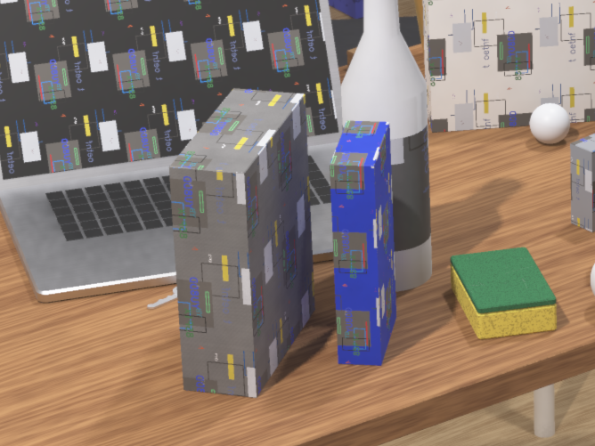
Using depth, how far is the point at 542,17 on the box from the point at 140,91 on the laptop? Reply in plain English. 0.4 m or so.
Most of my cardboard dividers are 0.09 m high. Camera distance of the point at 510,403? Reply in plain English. Around 4.61 m.
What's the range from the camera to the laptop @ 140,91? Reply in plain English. About 3.24 m.
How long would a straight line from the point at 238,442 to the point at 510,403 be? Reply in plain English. It comes to 1.88 m.
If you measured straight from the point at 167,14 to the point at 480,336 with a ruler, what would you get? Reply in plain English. About 0.54 m, straight-line.
